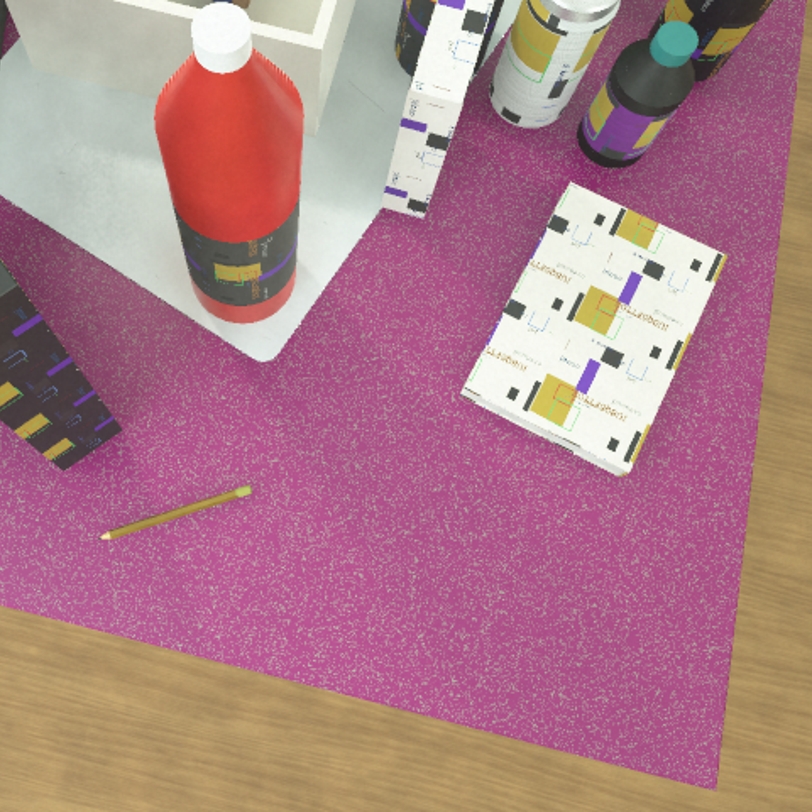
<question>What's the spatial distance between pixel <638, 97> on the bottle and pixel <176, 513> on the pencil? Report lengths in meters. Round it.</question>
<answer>0.48</answer>
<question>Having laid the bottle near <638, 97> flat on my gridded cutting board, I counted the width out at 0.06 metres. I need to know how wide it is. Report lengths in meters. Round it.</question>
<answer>0.06</answer>
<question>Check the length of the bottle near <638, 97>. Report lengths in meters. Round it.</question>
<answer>0.14</answer>
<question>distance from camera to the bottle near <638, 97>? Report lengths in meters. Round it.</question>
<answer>0.72</answer>
